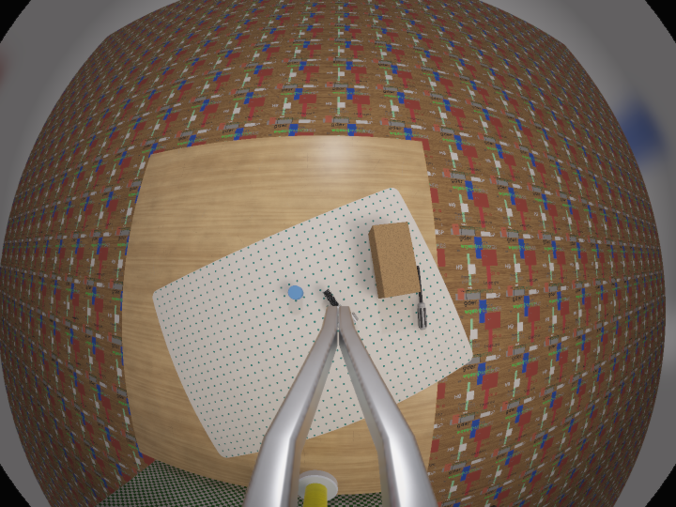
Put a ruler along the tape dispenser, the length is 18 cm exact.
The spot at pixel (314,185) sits 50 cm from the camera.
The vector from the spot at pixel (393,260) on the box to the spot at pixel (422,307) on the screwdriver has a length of 11 cm.
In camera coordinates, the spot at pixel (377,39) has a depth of 147 cm.
